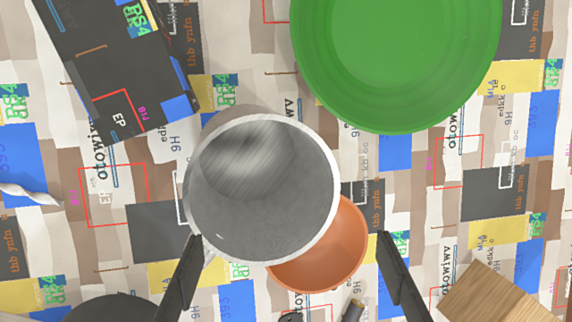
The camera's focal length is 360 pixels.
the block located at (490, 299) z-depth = 0.322 meters
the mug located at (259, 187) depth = 0.302 meters
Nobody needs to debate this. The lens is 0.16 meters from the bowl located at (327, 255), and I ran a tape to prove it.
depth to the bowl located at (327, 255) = 0.16 meters
